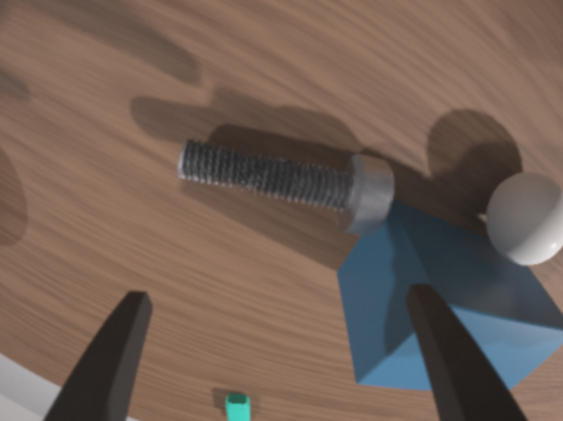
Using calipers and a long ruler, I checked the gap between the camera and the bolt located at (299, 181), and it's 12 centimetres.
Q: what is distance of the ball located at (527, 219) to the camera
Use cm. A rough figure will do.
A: Roughly 11 centimetres
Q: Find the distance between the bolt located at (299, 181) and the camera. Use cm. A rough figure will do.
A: 12 centimetres
